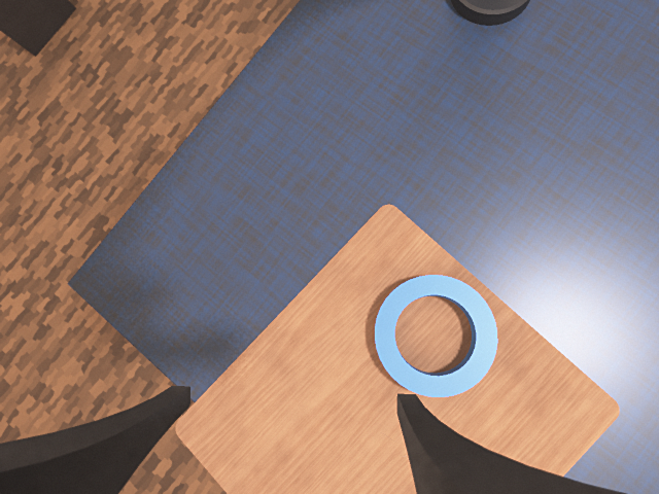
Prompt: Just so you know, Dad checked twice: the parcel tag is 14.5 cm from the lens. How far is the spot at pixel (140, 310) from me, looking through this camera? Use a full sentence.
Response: The camera is separated from the spot at pixel (140, 310) by 50.4 cm.

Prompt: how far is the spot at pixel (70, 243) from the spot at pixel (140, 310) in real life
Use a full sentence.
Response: As the crow flies, the spot at pixel (140, 310) to the spot at pixel (70, 243) is 101.6 cm.

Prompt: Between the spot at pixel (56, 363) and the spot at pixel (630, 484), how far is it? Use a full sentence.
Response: Between the spot at pixel (630, 484) and the spot at pixel (56, 363), the distance is 137.7 cm.

